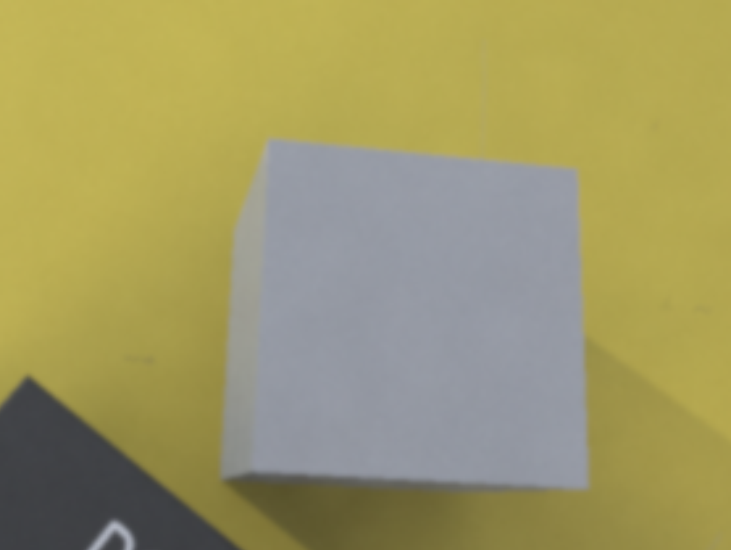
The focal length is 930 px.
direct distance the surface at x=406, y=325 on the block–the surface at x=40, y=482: 5.6 cm
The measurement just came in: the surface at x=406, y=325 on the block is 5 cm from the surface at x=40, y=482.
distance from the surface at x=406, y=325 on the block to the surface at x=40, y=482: 5 cm
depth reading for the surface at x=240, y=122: 16.7 cm
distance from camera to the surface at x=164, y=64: 16.6 cm
